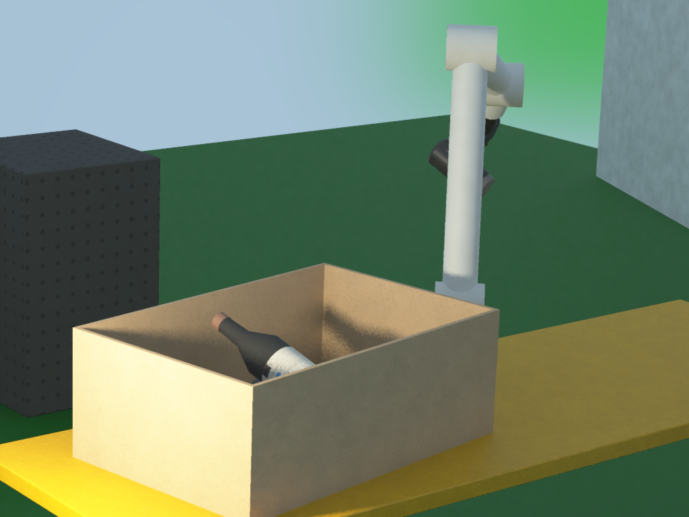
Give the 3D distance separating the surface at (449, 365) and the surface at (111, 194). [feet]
7 feet.
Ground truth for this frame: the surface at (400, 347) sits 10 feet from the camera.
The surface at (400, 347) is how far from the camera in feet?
10 feet.
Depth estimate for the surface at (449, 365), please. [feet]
10 feet.
